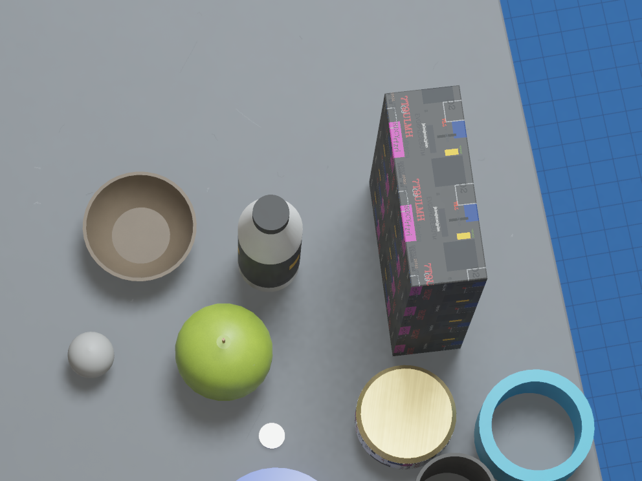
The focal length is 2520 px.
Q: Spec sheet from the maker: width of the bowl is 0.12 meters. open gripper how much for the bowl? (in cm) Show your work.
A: Physical size = 12.0 cm (as stated)
There's nothing to calculate: the width is 12.0 cm.
